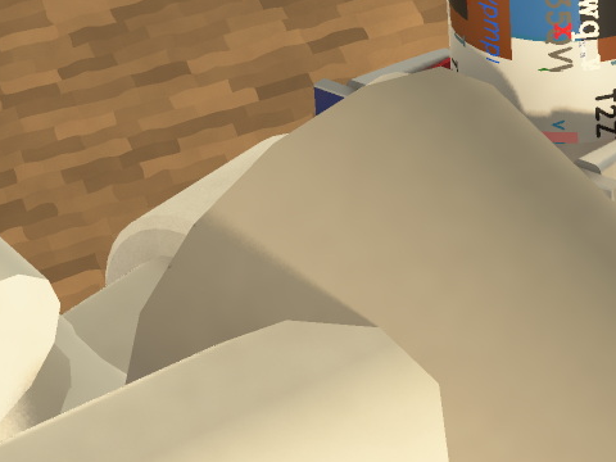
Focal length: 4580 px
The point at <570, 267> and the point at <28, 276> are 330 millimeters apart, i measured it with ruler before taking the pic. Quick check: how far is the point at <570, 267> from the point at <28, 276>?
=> 330 millimeters.
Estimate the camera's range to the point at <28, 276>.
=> 1366 millimeters.
